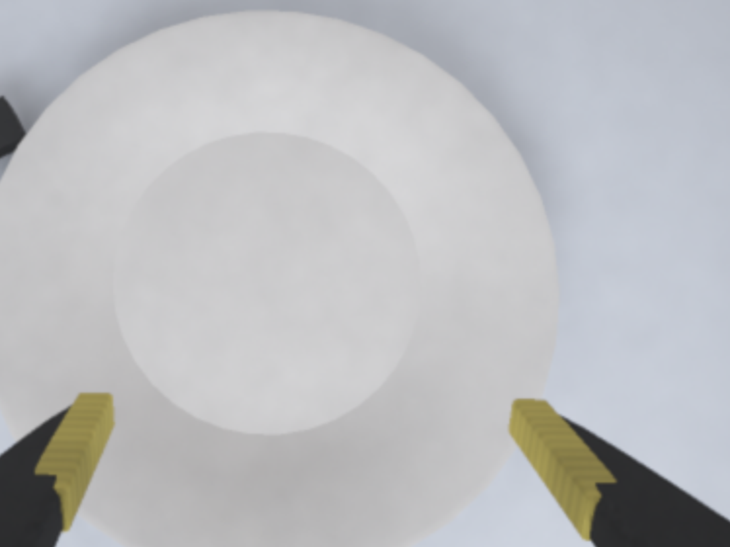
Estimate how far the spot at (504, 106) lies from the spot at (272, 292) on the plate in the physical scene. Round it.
Around 13 cm.
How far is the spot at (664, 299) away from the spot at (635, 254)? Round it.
Around 2 cm.
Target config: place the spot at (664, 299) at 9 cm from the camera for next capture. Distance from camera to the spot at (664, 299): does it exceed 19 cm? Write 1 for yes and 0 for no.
1
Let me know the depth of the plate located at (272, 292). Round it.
Around 23 cm.
